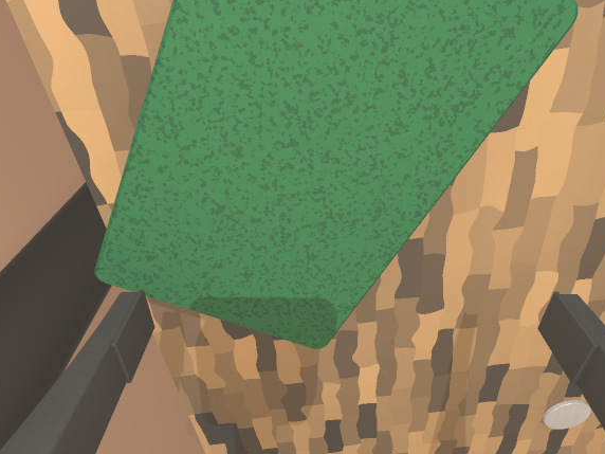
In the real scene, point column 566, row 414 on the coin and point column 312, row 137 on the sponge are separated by 0.21 m, point to point.
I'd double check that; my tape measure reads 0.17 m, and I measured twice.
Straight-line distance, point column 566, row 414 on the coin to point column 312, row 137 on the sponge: 0.17 m.
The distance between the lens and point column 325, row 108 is 0.07 m.
